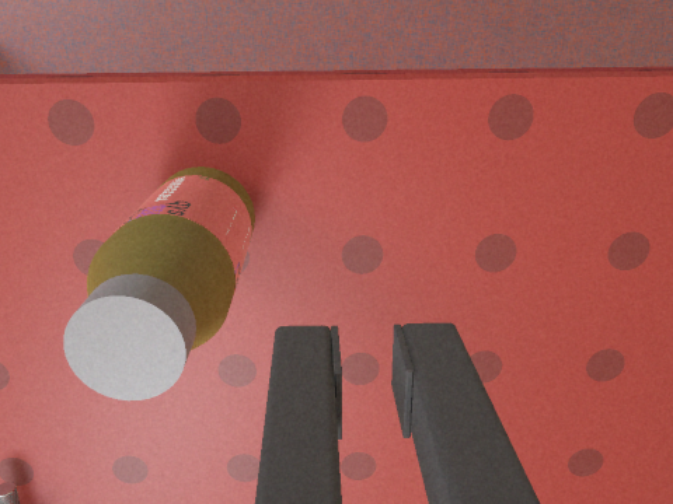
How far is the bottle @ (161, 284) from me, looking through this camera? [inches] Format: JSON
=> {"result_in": 5.7}
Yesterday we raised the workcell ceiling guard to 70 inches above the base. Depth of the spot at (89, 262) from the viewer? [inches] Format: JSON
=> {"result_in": 9.6}
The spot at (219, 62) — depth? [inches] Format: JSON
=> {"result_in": 37.6}
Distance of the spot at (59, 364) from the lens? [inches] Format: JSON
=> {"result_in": 10.3}
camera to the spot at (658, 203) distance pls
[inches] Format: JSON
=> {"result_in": 9.6}
